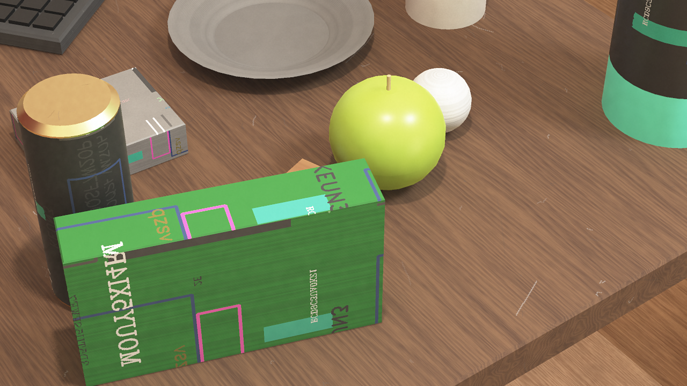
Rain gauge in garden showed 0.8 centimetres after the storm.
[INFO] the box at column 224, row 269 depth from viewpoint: 68.7 centimetres
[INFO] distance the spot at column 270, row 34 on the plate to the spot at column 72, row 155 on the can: 31.1 centimetres
